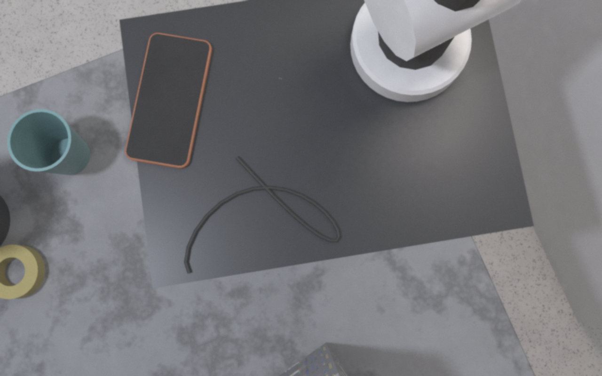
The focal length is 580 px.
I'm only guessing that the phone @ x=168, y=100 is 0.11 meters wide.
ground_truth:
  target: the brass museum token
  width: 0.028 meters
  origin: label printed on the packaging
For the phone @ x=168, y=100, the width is 0.08 meters.
